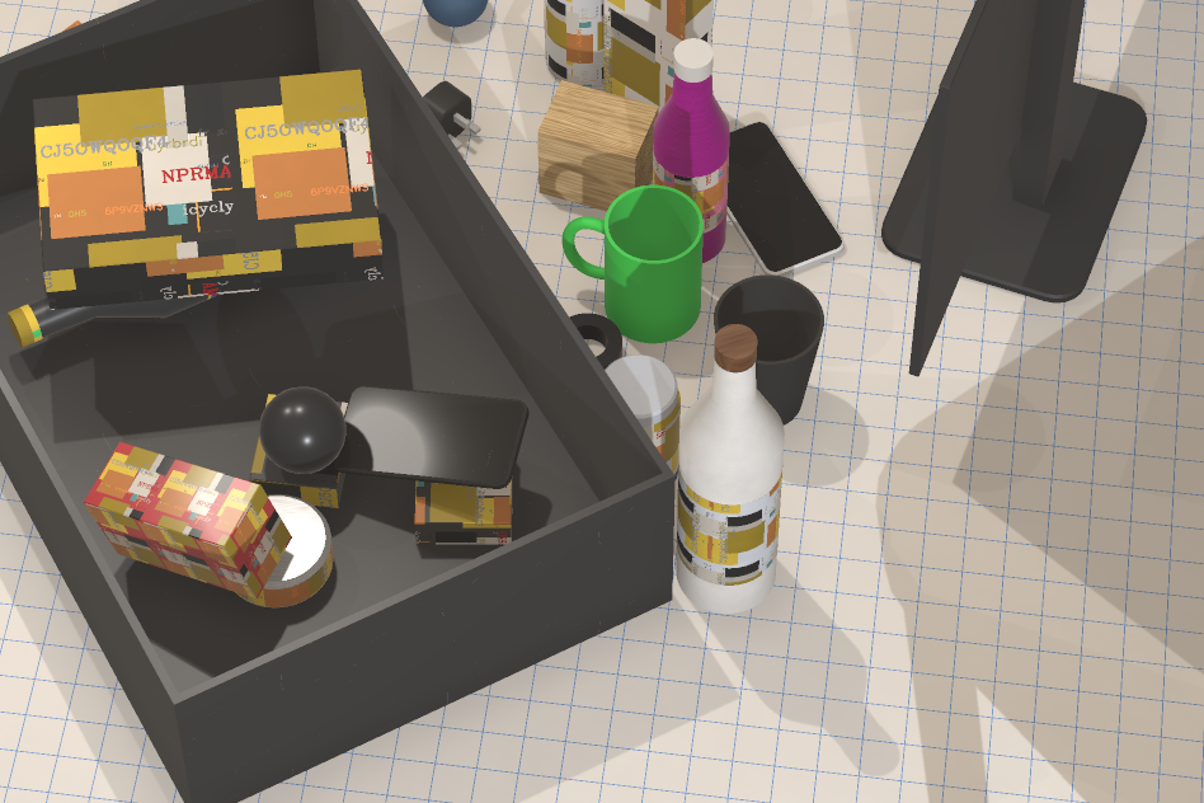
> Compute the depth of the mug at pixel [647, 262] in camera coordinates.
The camera is 3.02 meters from the mug at pixel [647, 262].
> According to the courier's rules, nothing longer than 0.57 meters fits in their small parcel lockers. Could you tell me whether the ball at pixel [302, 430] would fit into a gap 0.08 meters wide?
yes
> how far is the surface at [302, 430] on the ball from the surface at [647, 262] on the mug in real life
~0.3 meters
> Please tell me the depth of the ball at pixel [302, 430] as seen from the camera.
Around 2.95 meters.
